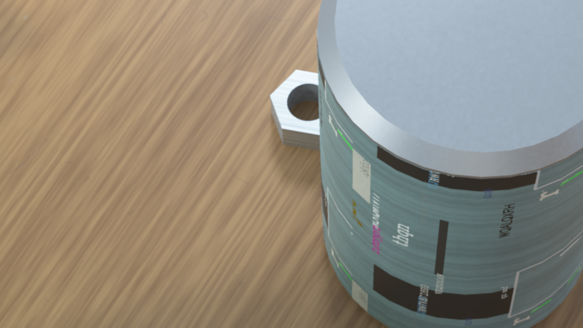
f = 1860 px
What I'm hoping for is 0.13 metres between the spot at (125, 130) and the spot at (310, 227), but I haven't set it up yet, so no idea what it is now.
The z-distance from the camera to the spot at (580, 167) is 0.42 metres.
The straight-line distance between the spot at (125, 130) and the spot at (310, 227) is 0.06 metres.
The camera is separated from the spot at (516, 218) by 0.43 metres.
